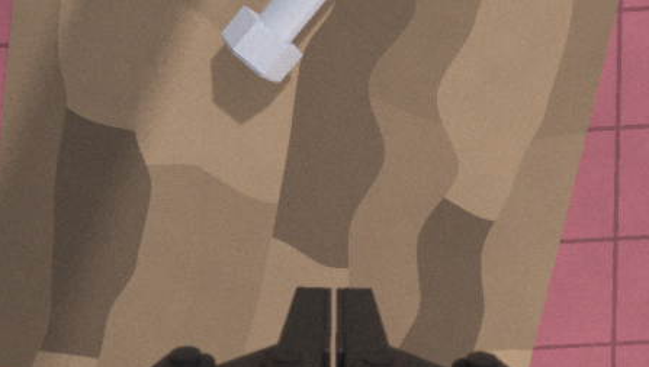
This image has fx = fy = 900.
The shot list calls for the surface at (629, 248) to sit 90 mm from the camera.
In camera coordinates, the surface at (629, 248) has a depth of 469 mm.
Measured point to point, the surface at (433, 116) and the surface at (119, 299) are 188 mm apart.
